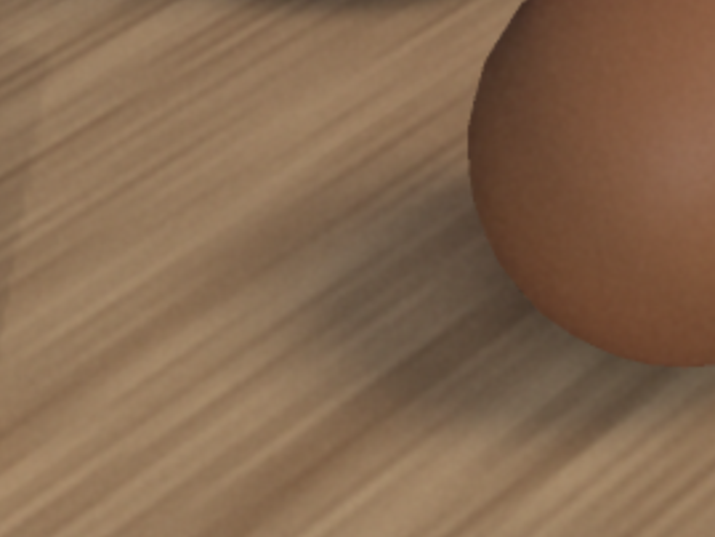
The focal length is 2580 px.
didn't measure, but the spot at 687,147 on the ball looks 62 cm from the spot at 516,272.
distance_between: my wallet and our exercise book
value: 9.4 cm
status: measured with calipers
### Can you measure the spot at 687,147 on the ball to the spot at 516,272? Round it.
around 3 cm

